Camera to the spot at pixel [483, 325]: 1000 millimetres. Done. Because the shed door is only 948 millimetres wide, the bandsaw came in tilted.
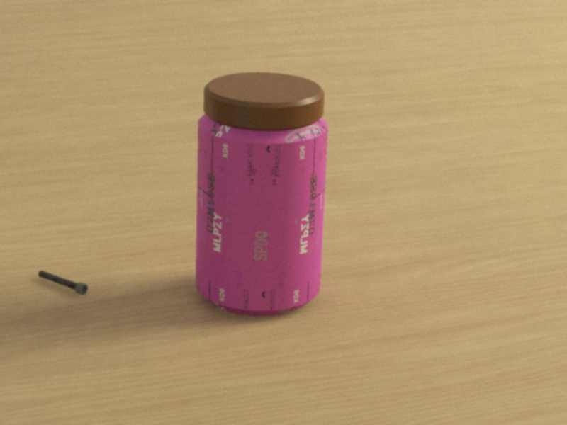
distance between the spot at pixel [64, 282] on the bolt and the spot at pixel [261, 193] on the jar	167 millimetres.
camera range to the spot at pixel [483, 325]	1000 millimetres.
